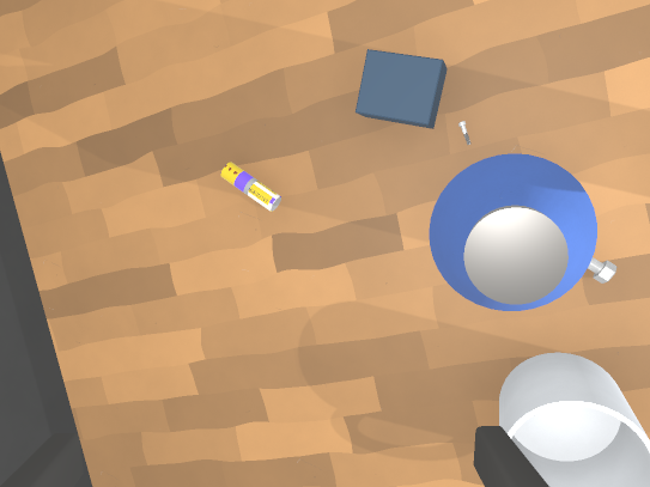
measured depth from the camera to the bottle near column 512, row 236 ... 15.8 cm.
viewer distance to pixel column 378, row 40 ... 37.3 cm.
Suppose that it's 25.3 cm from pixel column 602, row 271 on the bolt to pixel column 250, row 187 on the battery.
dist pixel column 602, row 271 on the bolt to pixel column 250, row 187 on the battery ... 25.3 cm.
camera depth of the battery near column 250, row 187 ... 40.2 cm.
